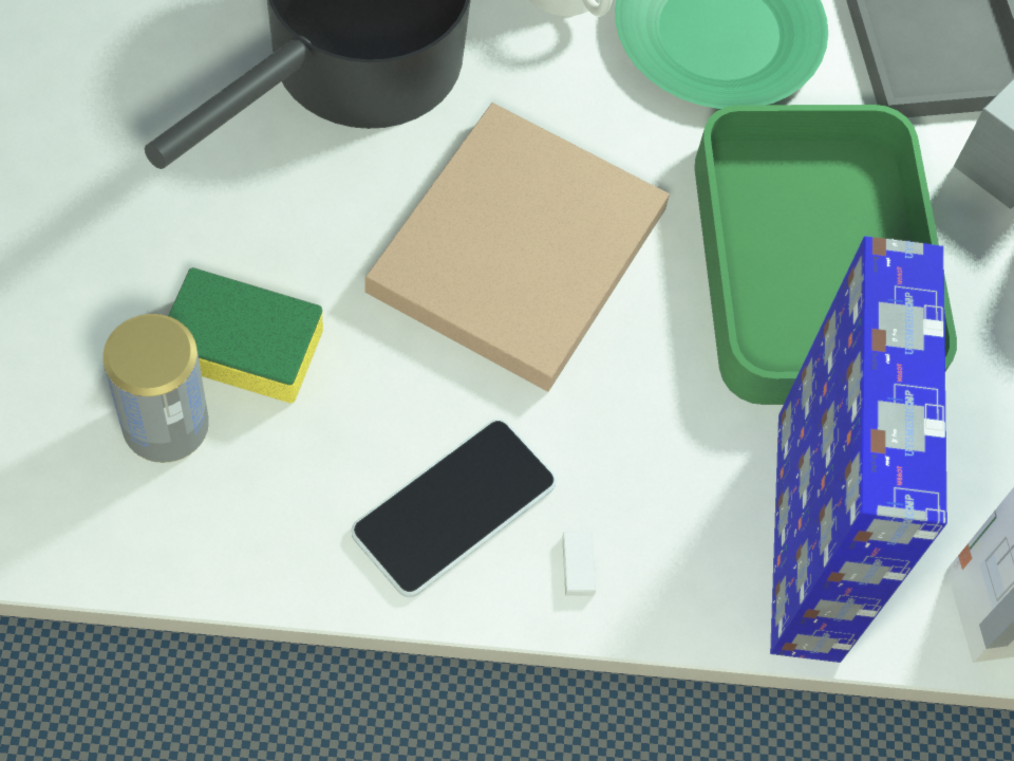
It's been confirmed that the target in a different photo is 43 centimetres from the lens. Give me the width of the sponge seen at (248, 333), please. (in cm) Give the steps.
Distance ≈ 138.7 cm
Edge pixels: (227, 384), (256, 287)
Size in the image = sqrt((256 - 227)^2 + (384 - 287)^2) = 101 px
Focal length ≈ 1790 px
Physical size = distance * size in the image / focal length = 138.7 * 101 / 1790 = 7.8 cm
